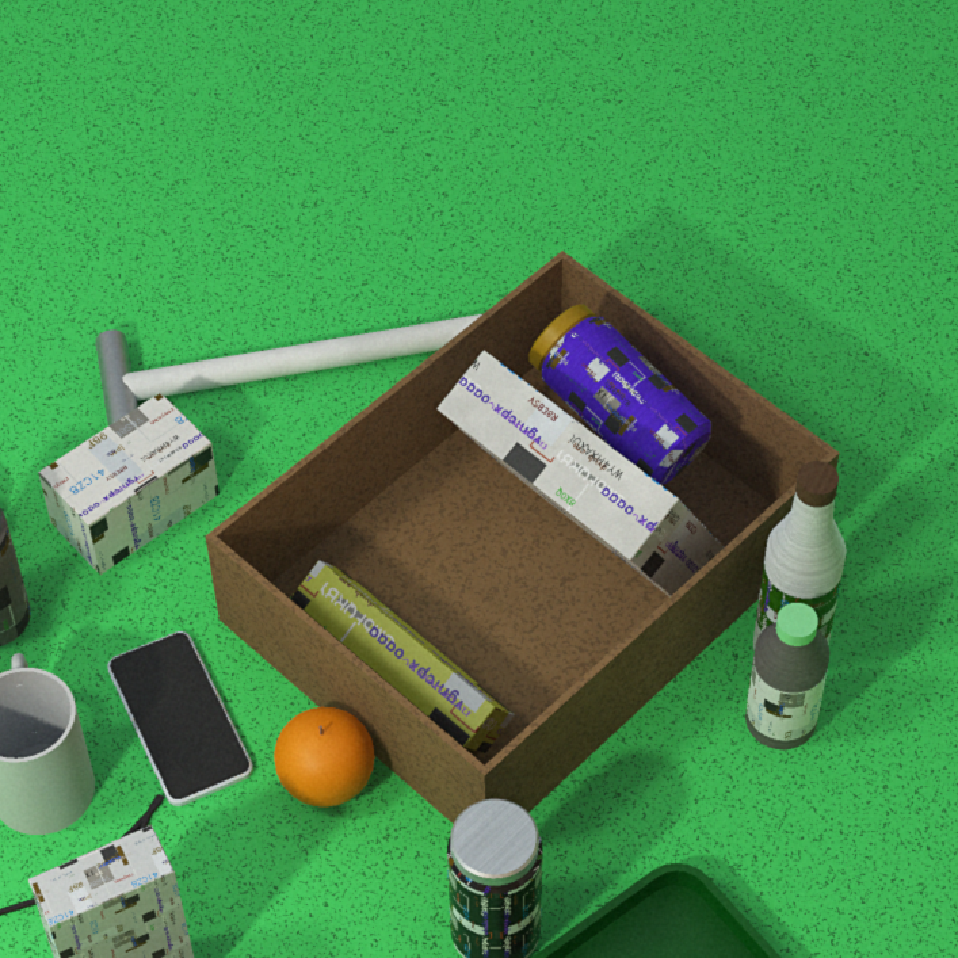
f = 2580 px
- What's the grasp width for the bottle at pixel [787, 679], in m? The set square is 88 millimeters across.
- 0.05 m.
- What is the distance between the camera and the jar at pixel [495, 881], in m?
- 1.79 m.
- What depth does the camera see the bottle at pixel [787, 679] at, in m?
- 1.93 m.
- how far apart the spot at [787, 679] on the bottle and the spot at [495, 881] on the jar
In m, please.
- 0.29 m.
